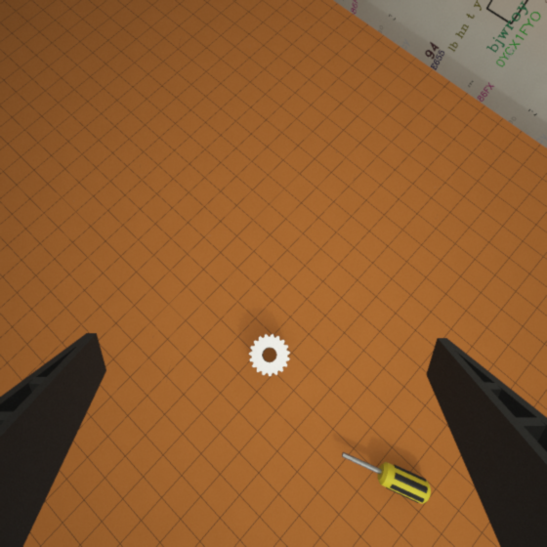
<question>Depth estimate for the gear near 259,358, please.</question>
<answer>14.3 in</answer>
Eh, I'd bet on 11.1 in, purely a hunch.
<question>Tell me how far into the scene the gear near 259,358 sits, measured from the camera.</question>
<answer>14.3 in</answer>
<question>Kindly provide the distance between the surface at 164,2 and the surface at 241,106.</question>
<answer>8.2 in</answer>
